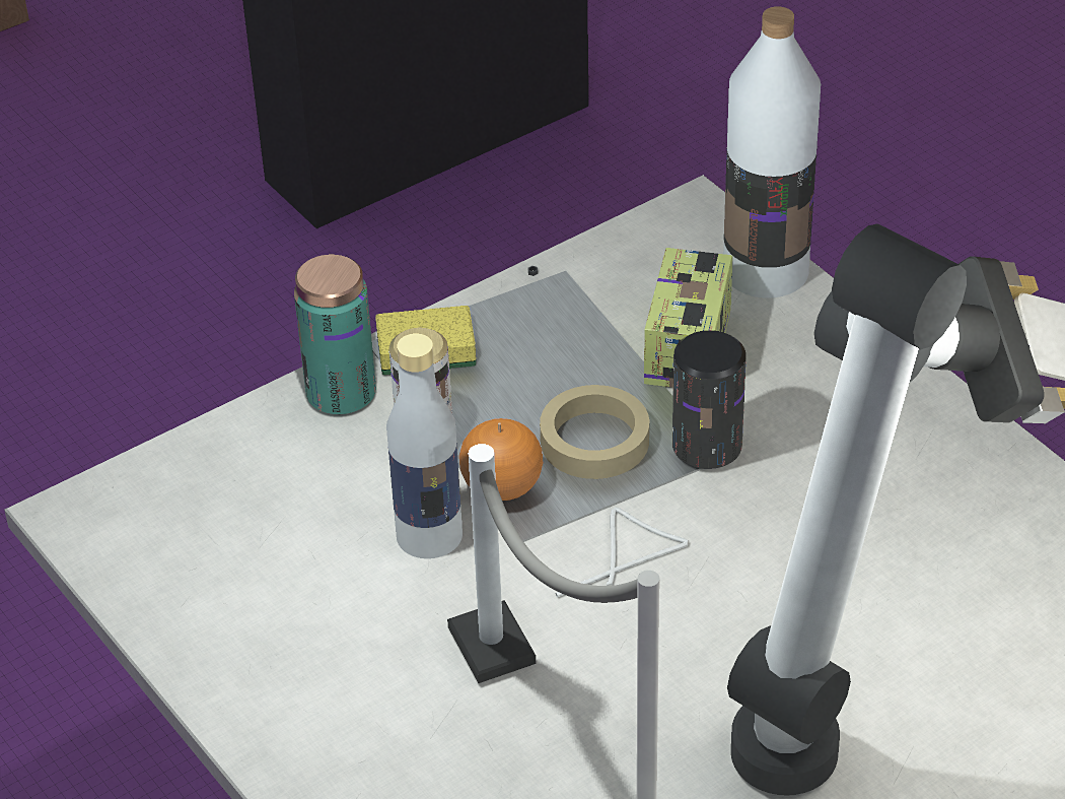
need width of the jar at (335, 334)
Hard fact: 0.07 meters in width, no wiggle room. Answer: 0.07 meters
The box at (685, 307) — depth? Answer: 2.59 meters
